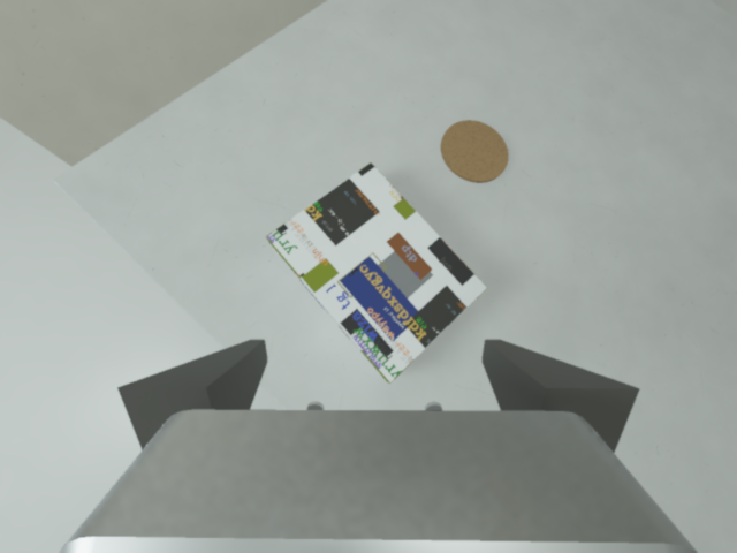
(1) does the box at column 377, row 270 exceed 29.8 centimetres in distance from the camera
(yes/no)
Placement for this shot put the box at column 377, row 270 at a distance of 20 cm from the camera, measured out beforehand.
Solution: No
